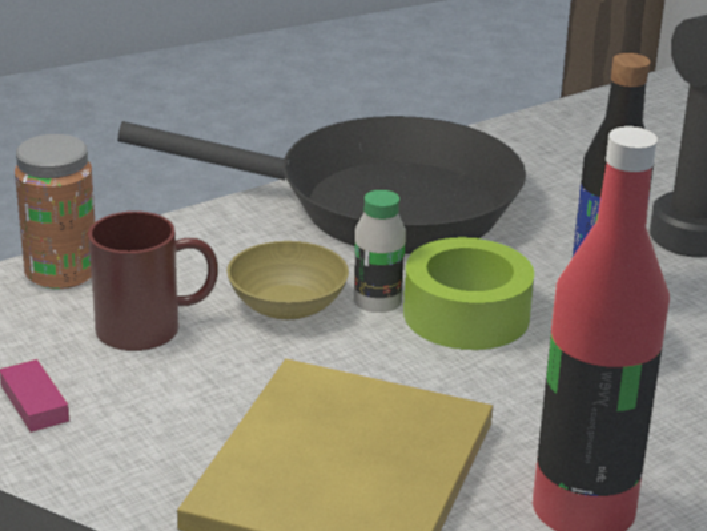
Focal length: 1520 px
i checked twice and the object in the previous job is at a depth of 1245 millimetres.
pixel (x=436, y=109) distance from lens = 3768 millimetres
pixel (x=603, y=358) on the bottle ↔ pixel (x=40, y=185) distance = 545 millimetres
